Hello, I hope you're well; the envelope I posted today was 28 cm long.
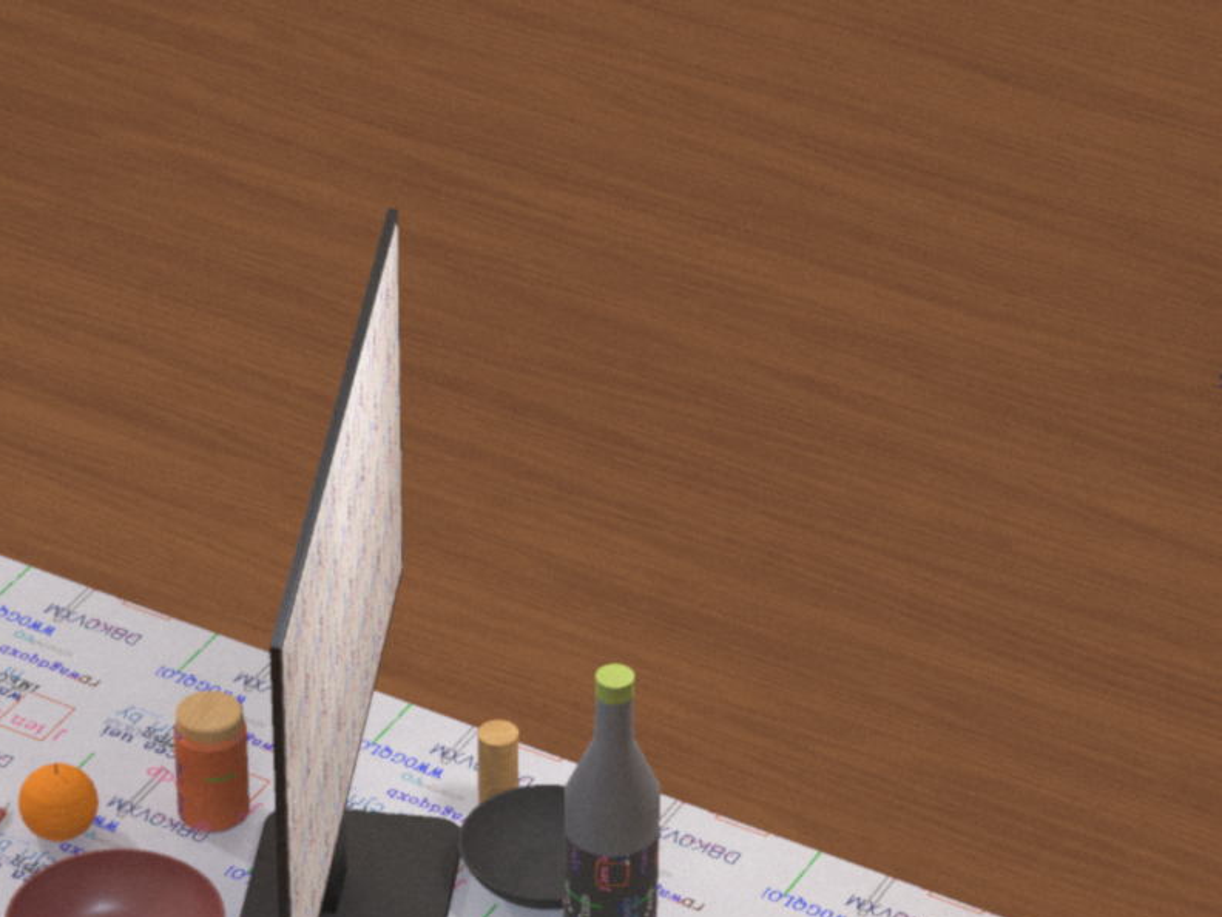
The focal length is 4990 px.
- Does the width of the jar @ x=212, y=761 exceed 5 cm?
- yes
